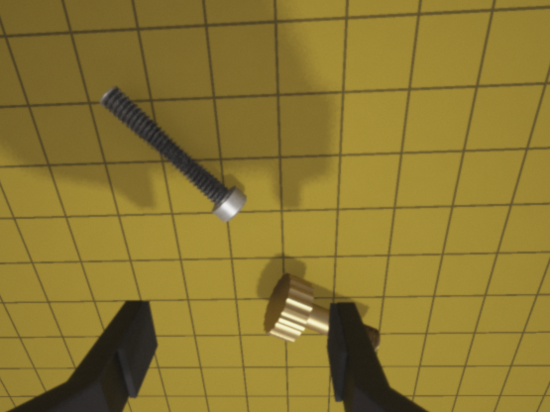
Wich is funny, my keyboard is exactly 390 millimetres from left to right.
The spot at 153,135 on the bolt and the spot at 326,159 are 58 millimetres apart.
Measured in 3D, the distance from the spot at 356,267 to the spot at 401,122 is 59 millimetres.
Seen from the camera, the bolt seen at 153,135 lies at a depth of 108 millimetres.
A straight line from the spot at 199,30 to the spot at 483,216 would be 117 millimetres long.
